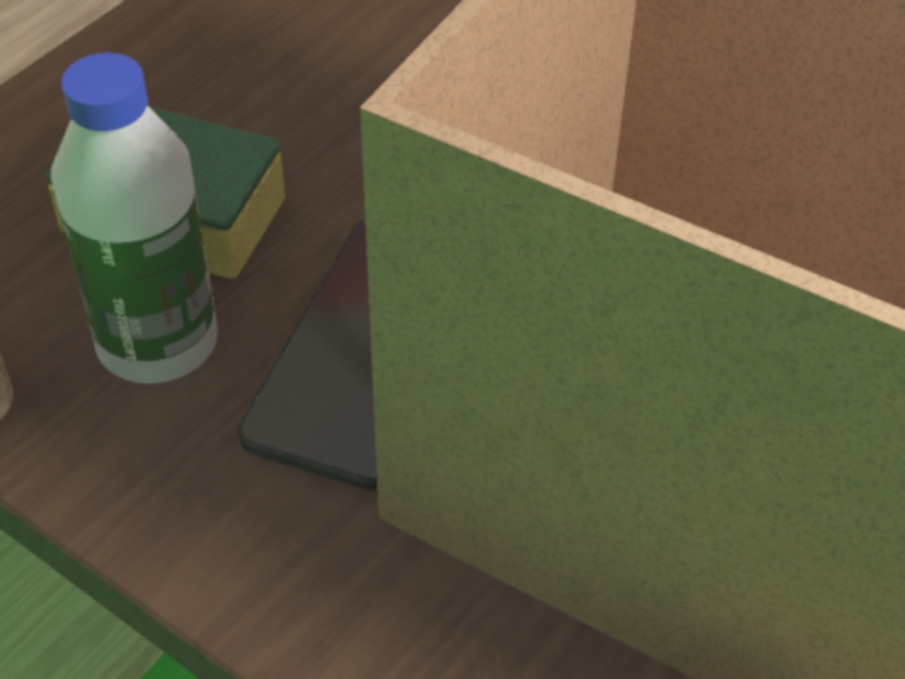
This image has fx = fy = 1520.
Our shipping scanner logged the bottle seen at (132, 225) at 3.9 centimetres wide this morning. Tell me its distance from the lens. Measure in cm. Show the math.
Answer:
True size: about 3.9 cm (as stated)
Endpoints: (65, 234), (195, 201)
Size in the image = sqrt((195 - 65)^2 + (234 - 201)^2) = 134 px
Depth = focal length * true size / size in the image = 1520 * 3.9 / 134 = 44.2 cm
